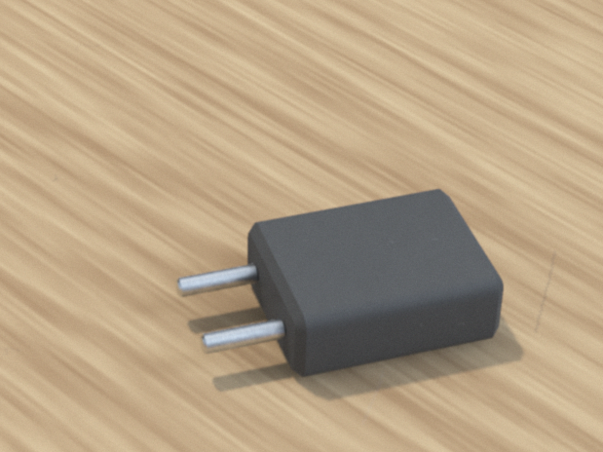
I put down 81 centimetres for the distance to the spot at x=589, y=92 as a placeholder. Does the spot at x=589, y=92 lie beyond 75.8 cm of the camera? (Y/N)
N

